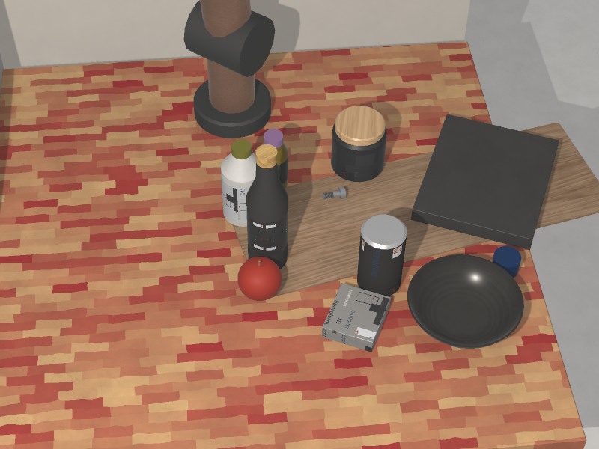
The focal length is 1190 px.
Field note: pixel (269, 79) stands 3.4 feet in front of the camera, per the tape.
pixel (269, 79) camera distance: 3.4 feet
